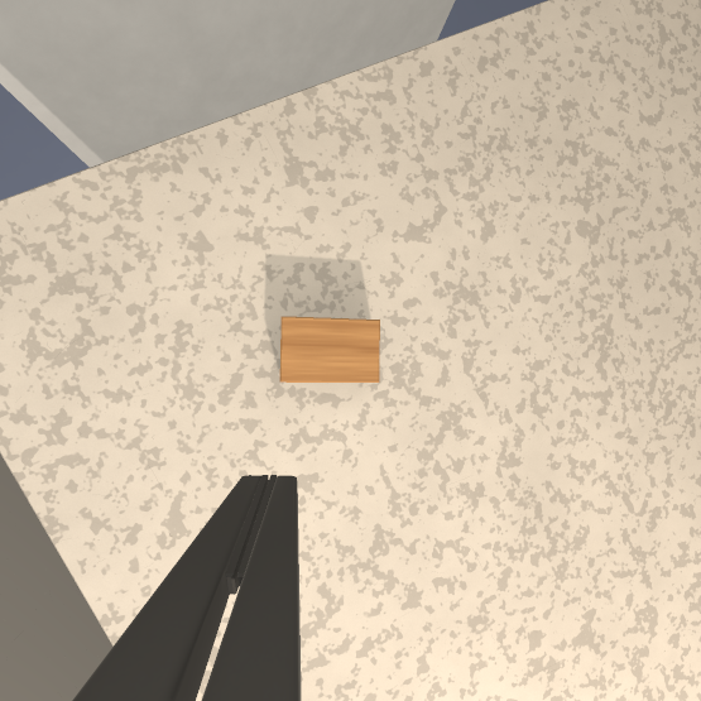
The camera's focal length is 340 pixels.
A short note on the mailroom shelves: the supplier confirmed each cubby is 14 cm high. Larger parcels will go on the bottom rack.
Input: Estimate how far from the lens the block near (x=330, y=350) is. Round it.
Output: 19 cm
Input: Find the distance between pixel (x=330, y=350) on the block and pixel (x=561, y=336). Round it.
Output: 17 cm
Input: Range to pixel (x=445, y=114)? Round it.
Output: 23 cm
